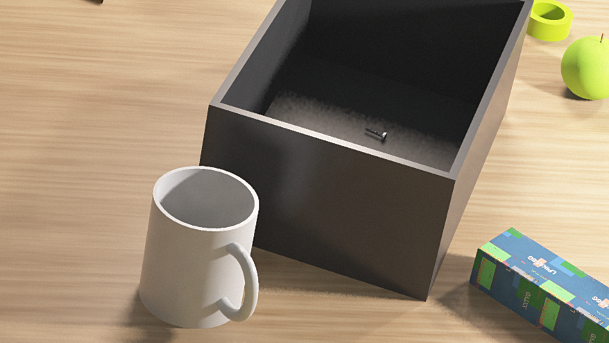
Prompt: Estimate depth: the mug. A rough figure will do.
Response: 1.6 meters from the camera.

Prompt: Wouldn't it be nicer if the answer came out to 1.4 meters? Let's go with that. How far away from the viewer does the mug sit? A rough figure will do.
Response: The camera is 1.6 meters from the mug.

